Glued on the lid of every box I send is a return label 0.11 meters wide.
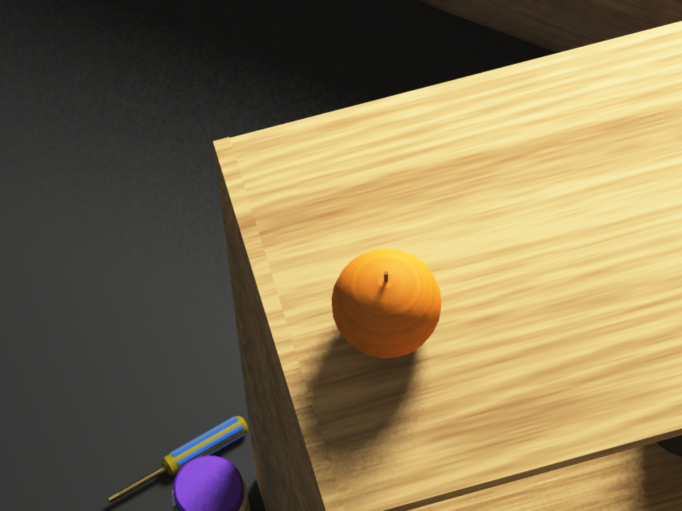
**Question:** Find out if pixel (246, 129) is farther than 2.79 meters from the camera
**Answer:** No.

